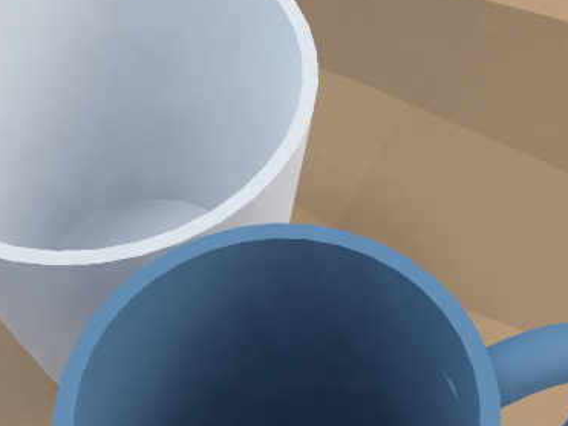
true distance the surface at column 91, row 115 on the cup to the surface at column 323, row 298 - 4.4 inches
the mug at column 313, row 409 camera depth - 9.8 inches
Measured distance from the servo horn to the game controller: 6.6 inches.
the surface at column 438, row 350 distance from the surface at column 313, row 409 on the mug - 2.1 inches
